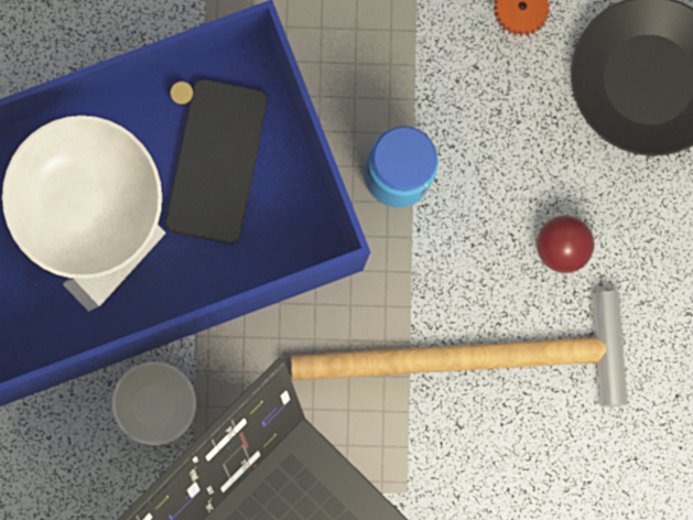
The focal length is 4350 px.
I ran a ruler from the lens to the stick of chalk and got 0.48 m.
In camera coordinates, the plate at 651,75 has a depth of 4.26 m.
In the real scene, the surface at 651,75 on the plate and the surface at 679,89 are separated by 0.03 m, point to point.
